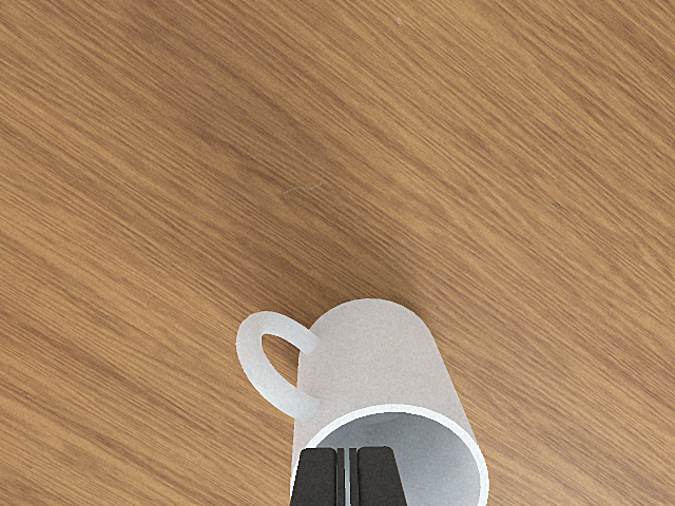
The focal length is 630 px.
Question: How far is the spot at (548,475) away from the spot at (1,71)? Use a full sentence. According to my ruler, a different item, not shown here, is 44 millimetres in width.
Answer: The straight-line distance between the spot at (548,475) and the spot at (1,71) is 339 millimetres.

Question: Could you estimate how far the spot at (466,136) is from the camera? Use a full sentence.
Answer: Measured from the camera, the spot at (466,136) is 289 millimetres away.

